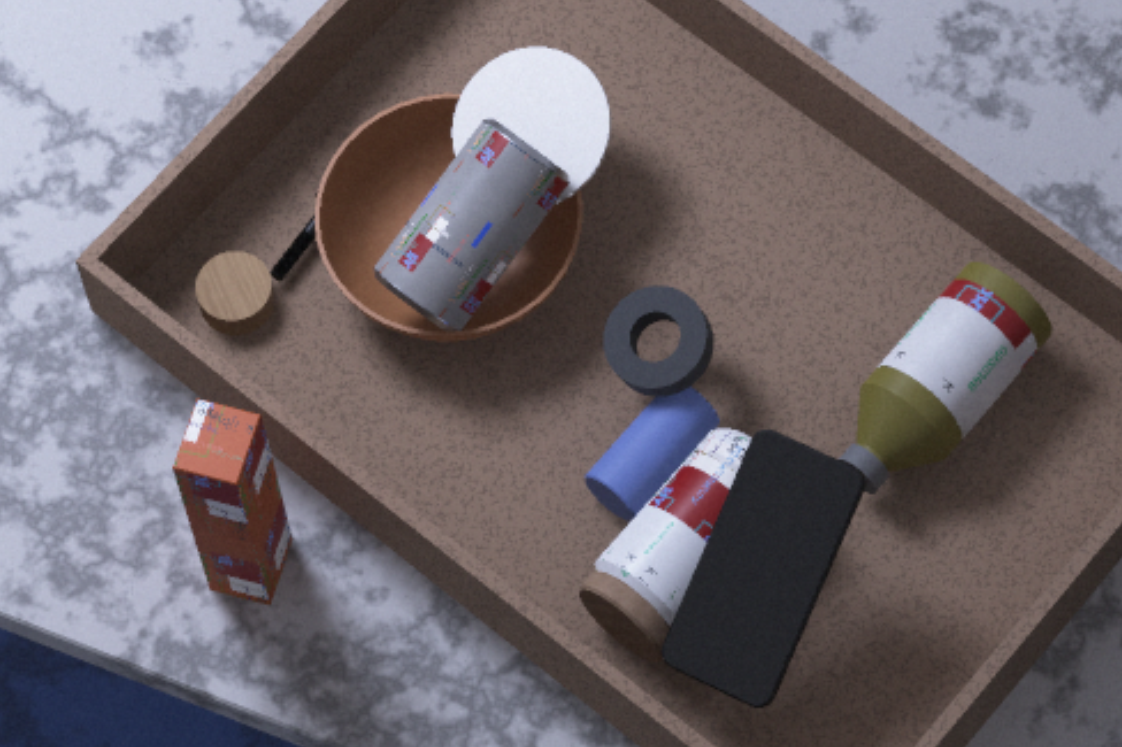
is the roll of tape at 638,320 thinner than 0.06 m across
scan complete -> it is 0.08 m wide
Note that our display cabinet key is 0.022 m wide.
No.
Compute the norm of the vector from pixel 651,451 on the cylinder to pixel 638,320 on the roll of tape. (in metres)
0.1
